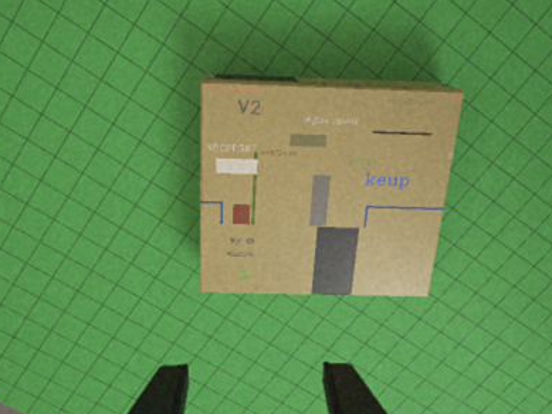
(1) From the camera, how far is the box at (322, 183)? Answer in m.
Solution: 0.229 meters
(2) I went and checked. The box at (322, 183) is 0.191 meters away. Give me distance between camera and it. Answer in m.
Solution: 0.191 meters
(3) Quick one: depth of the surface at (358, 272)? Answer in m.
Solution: 0.206 meters
